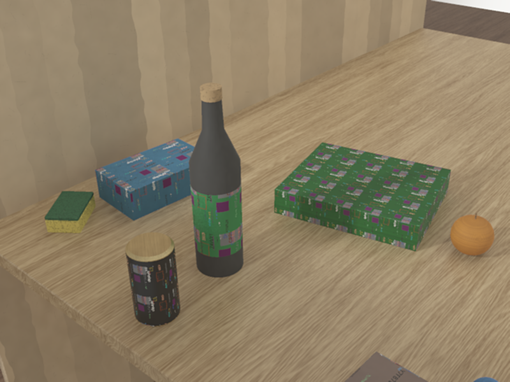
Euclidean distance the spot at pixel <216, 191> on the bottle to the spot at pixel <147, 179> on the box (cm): 26.8
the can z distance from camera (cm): 82.4
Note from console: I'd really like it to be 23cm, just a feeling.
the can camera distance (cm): 82.4
